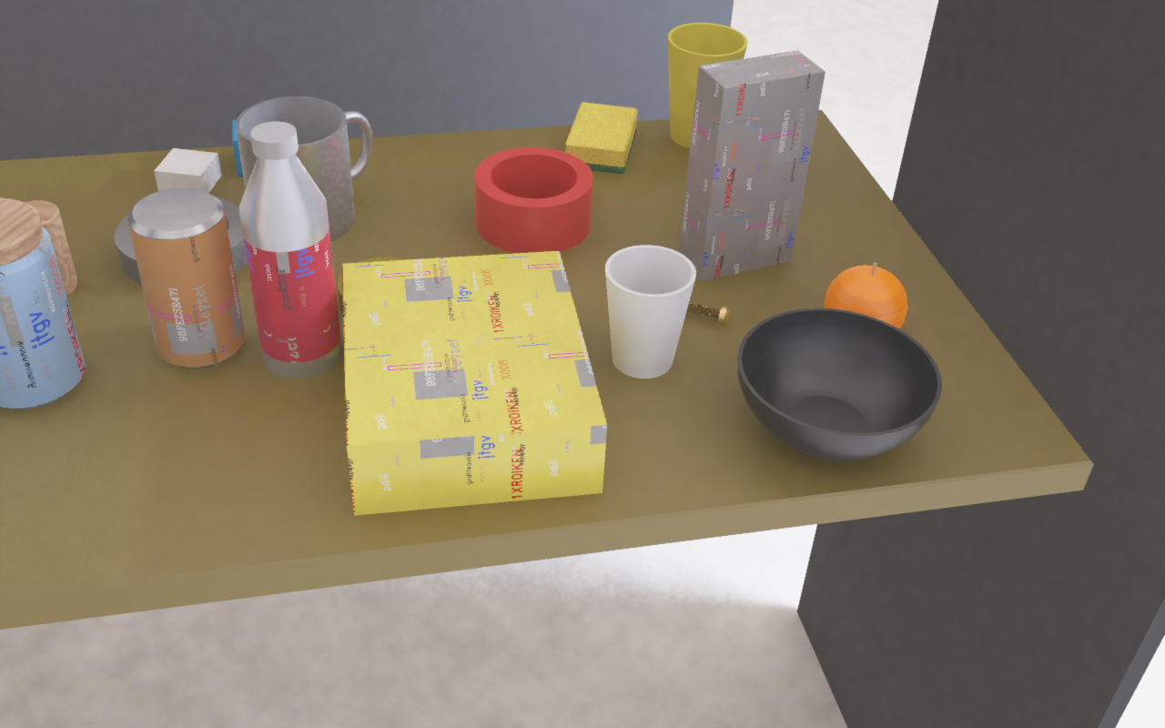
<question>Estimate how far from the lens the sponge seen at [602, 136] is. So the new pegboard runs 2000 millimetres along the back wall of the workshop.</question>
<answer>About 1170 millimetres.</answer>
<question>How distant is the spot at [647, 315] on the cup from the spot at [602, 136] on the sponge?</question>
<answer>About 342 millimetres.</answer>
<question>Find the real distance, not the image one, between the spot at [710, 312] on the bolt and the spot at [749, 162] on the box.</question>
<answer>About 124 millimetres.</answer>
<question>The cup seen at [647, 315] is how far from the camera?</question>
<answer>About 882 millimetres.</answer>
